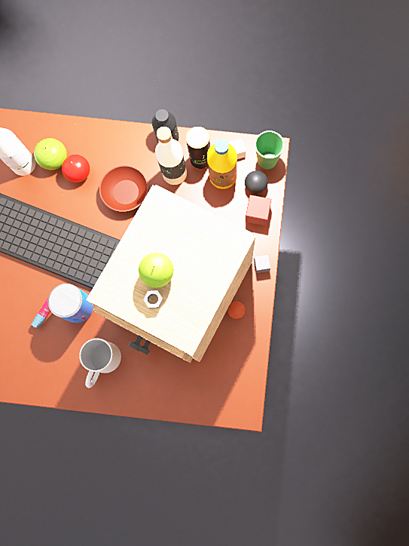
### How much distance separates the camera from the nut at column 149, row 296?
1142mm

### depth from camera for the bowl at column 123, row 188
1447mm

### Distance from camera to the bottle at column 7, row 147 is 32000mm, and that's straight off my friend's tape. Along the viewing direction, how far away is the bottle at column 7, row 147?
I think there's been a mix-up: it looks like 1326mm, not 32000mm.

